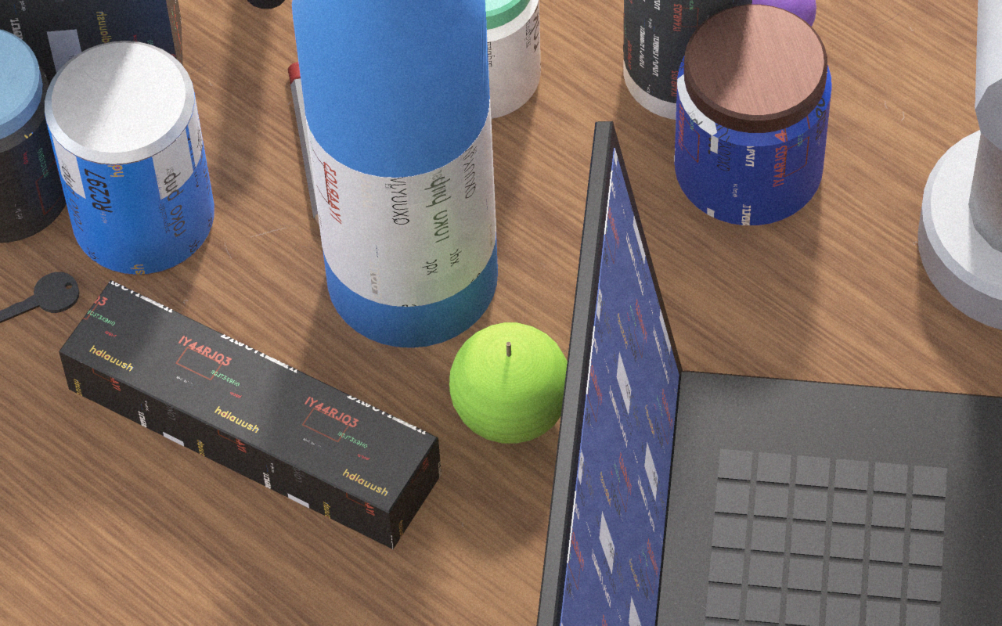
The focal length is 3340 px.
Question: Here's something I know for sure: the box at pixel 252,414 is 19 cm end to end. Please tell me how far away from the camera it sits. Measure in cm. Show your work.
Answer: Physical span: about 19.0 cm (your figure)
Edges: (77, 326), (425, 498)
Span in the image = sqrt((425 - 77)^2 + (498 - 326)^2) = 388 px
Distance = focal length * physical span / span in the image = 3340 * 19.0 / 388 = 163.6 cm
